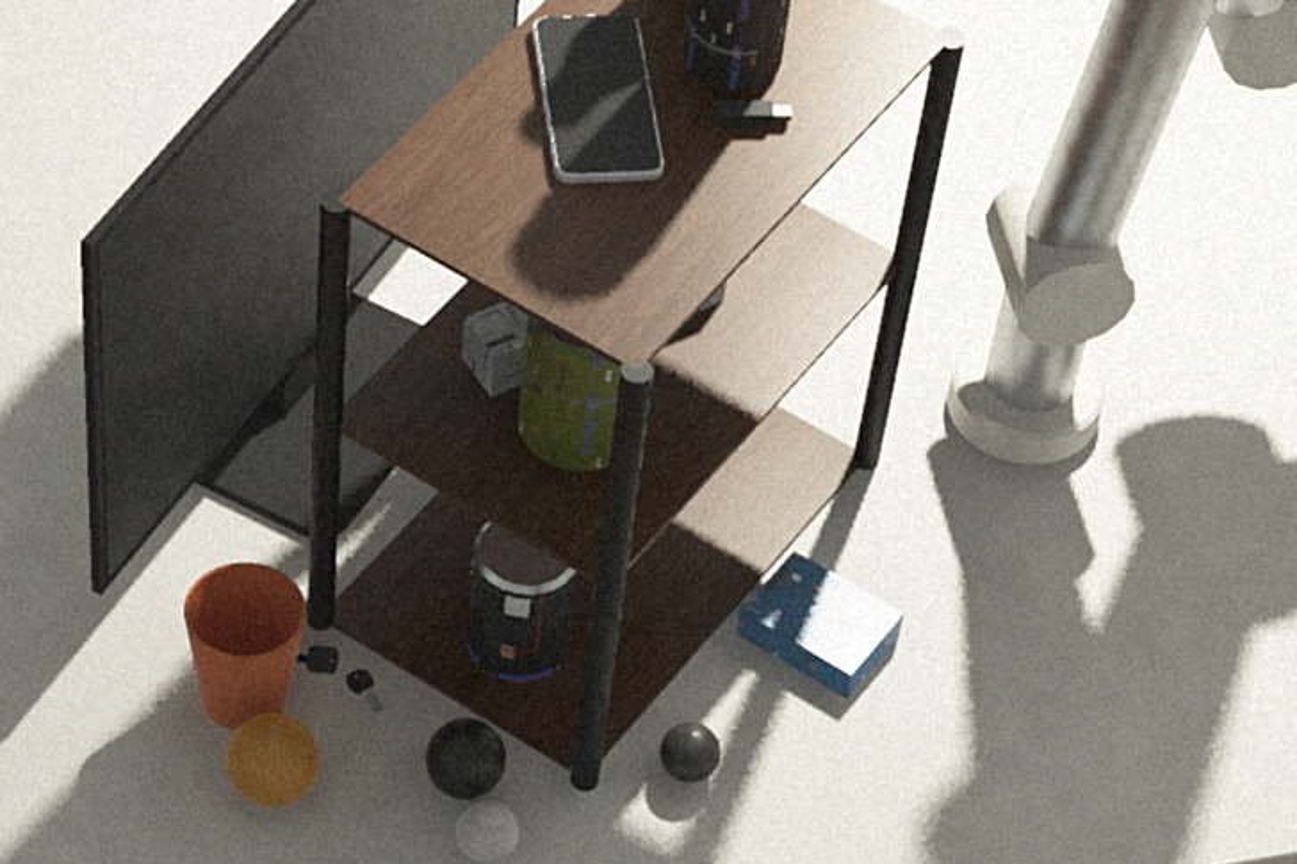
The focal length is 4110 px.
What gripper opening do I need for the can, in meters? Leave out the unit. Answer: 0.07
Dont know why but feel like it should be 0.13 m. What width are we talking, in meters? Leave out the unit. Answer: 0.07
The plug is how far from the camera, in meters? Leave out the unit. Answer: 2.65
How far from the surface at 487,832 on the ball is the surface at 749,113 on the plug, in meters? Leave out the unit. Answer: 0.52
